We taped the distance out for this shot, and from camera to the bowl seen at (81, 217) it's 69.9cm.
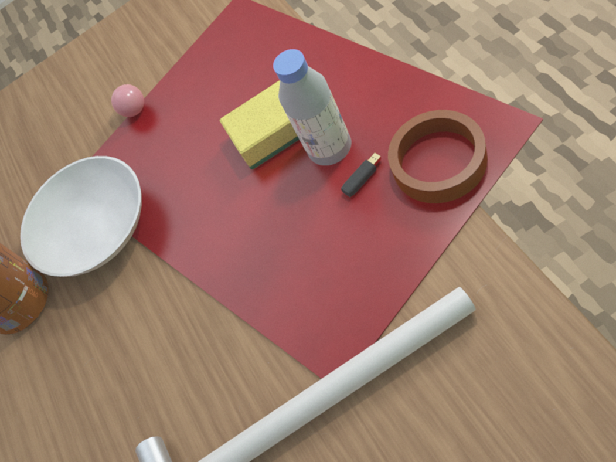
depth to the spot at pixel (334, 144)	62.2cm.
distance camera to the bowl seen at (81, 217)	69.9cm.
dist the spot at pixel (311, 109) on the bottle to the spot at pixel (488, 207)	72.9cm.
